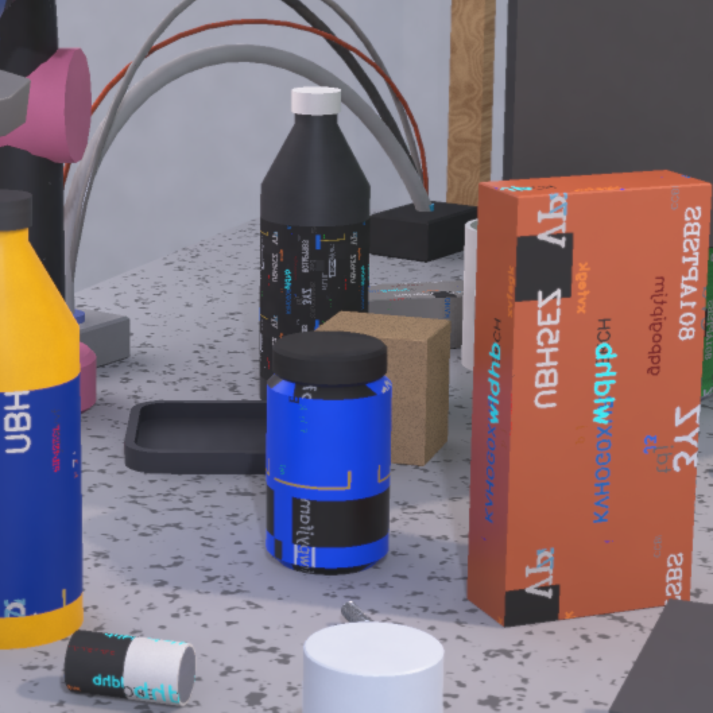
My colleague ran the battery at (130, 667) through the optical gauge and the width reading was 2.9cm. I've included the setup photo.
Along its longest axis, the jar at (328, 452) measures 13.8cm.
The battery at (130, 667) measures 2.9cm across.
